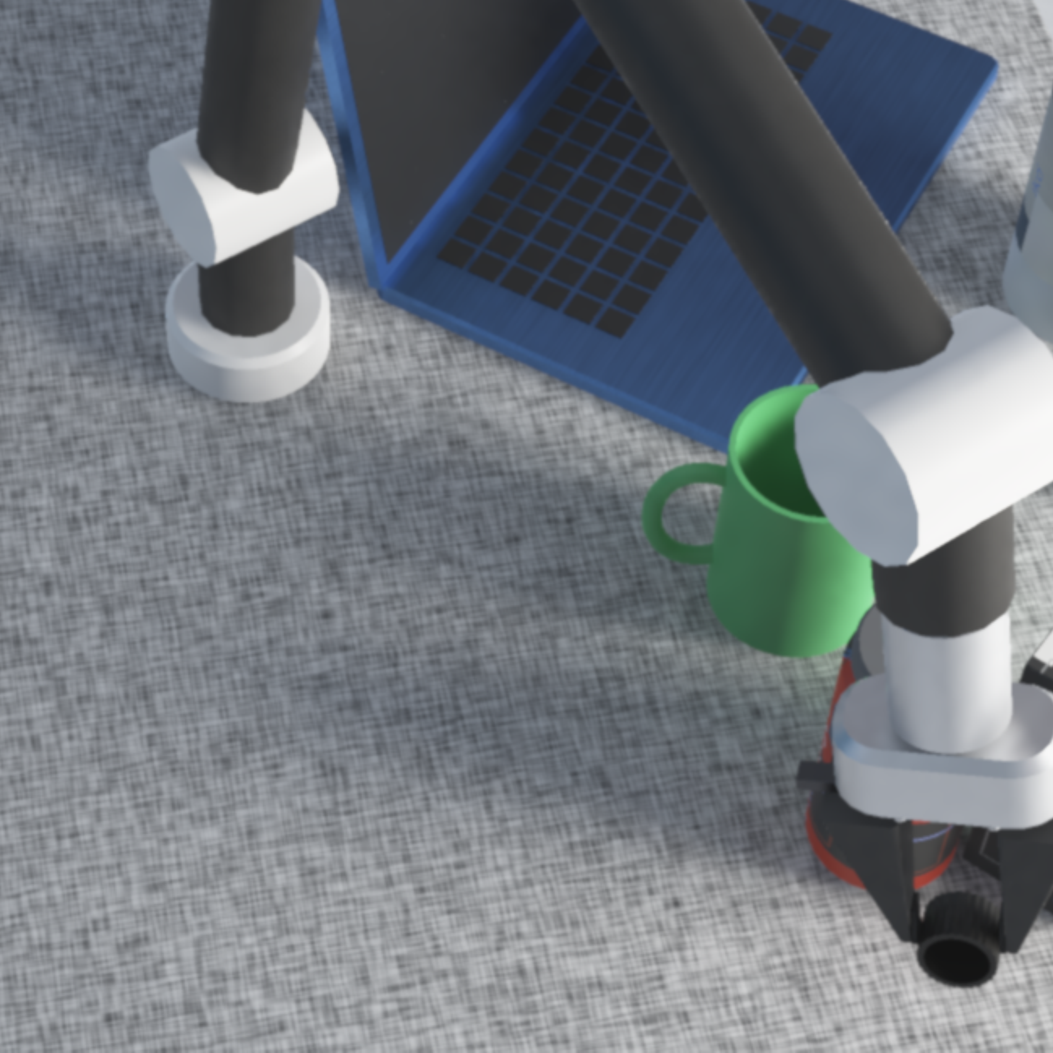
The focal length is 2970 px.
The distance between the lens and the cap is 1167 millimetres.
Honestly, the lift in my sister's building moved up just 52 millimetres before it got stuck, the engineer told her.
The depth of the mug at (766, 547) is 1380 millimetres.
